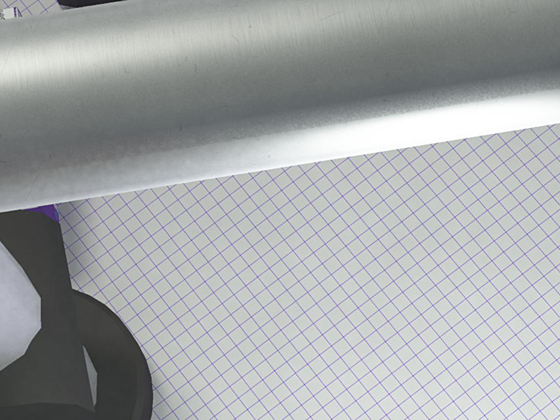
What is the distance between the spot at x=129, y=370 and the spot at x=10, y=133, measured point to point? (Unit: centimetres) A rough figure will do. Approximately 43 cm
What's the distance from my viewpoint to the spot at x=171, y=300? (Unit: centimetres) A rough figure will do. Approximately 128 cm
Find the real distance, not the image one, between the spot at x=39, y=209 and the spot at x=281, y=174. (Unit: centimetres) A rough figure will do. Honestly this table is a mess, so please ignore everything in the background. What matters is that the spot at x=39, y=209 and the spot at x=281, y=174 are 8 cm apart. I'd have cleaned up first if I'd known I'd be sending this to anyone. 8 cm
